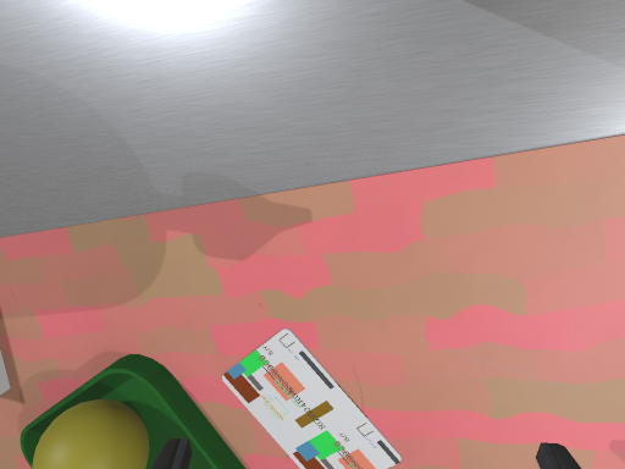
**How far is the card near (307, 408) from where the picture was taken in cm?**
23.3 centimetres

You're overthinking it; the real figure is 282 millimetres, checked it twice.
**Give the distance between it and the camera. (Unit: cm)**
28.2 centimetres

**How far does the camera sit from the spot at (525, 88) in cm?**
19.5 centimetres

